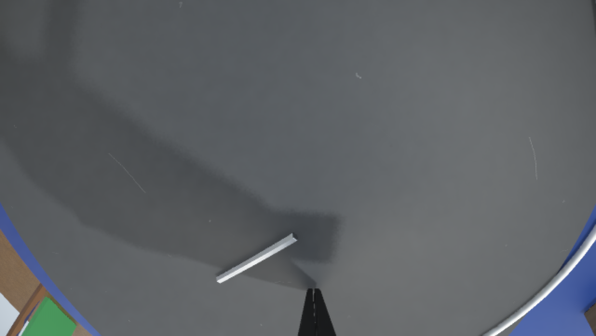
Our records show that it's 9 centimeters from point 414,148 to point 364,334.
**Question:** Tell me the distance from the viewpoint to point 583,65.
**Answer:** 4.7 centimeters

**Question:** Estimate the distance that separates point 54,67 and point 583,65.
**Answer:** 14.8 centimeters

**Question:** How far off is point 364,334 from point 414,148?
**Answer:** 9 centimeters

